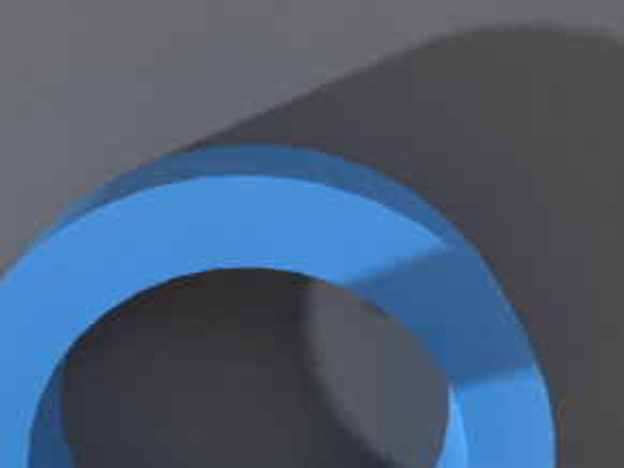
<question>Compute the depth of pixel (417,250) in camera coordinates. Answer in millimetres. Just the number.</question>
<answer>167</answer>
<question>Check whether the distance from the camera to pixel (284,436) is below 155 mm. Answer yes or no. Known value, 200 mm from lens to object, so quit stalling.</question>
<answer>no</answer>
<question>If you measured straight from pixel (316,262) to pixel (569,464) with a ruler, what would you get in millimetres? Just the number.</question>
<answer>75</answer>
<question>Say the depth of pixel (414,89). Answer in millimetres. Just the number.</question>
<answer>180</answer>
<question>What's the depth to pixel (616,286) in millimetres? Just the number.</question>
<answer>191</answer>
